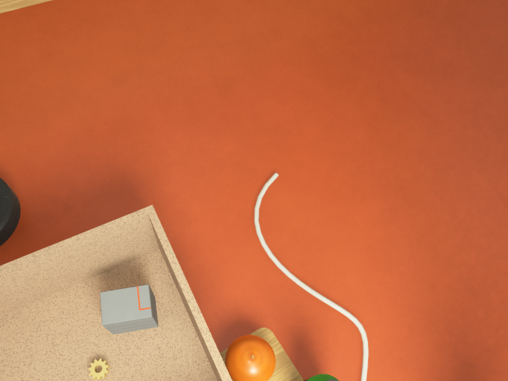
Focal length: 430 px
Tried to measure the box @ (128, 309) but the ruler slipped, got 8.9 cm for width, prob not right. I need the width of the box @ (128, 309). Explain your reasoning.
Depth ≈ 52.4 cm
Edge pixels: (101, 314), (156, 305)
Apparent size = sqrt((156 - 101)^2 + (314 - 305)^2) = 56 px
Actual size = depth * apparent size / focal length = 52.4 * 56 / 430 = 6.8 cm
